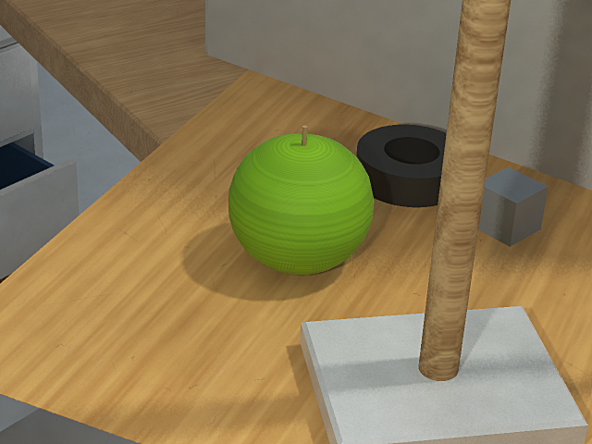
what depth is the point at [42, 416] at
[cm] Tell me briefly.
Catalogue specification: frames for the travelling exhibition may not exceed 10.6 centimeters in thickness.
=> Depth: 192.7 centimeters.
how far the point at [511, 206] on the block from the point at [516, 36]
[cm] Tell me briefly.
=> About 11.1 centimeters, straight-line.
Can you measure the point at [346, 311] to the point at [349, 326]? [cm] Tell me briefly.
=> About 3.5 centimeters apart.
